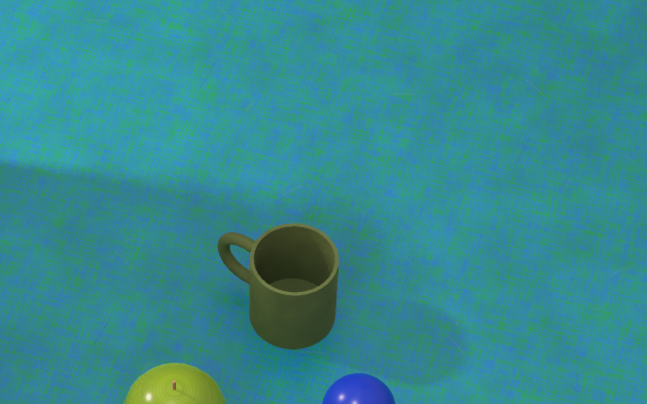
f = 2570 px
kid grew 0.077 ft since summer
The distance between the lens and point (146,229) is 7 ft.
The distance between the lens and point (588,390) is 7 ft.
